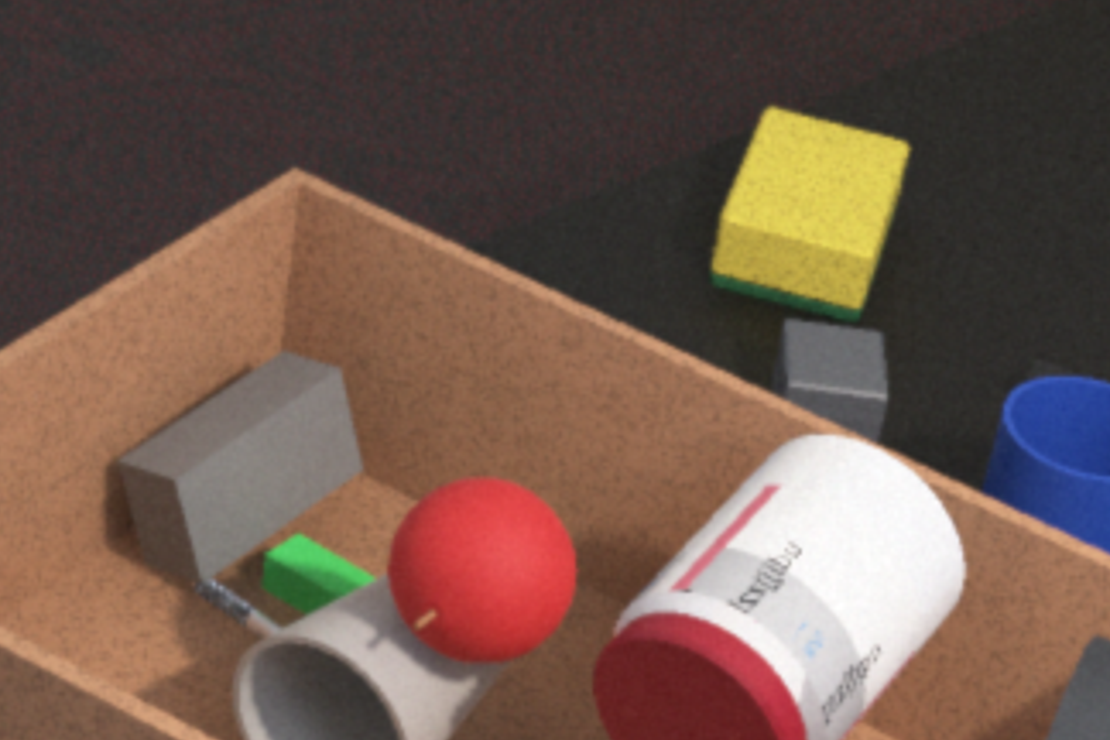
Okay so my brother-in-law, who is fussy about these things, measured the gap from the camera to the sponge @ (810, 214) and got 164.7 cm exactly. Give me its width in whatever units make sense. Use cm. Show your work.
Distance from the camera = 164.7 cm, as given
Opposite edges: (731, 193), (886, 234)
Span in the image = √((886 - 731)² + (234 - 193)²) = 160 px
Focal length ≈ 3610 px
Actual span = distance from the camera × span in the image / focal length = 164.7 × 160 / 3610 = 7.3 cm
